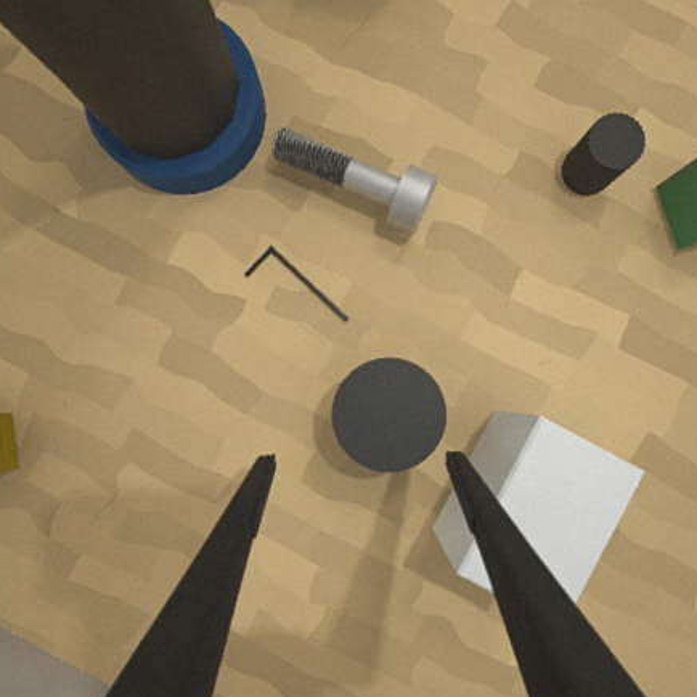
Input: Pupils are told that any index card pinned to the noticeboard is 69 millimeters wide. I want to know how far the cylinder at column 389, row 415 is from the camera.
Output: 190 millimeters
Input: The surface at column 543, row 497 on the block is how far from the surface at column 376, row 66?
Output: 237 millimeters
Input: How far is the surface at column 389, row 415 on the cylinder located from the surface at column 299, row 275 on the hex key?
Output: 93 millimeters
